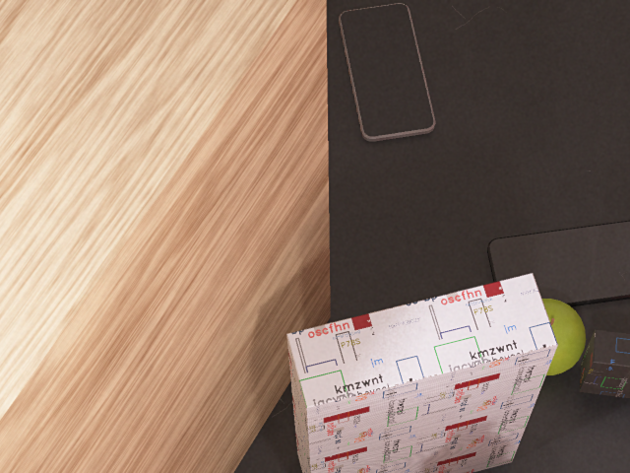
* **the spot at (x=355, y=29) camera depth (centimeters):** 143
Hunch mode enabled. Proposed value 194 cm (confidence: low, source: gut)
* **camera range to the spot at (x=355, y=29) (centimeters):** 143
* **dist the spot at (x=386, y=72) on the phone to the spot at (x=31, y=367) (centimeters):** 77
